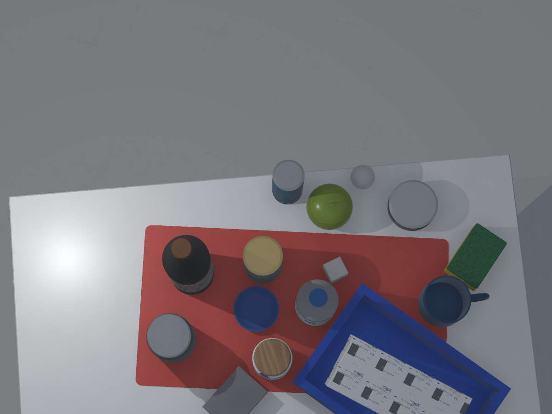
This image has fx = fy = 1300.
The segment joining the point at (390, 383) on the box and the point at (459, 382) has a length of 0.16 m.
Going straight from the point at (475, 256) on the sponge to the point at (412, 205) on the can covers 0.14 m.
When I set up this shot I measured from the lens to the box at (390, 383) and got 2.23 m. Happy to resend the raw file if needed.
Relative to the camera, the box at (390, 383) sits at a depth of 2.23 m.
